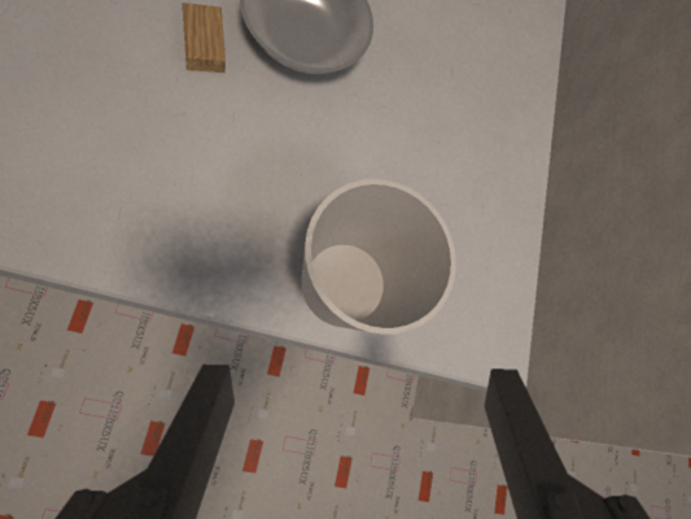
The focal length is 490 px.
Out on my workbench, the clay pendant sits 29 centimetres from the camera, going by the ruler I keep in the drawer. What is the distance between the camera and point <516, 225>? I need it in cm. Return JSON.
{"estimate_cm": 37.6}
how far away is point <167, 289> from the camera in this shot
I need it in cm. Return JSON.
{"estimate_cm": 29.6}
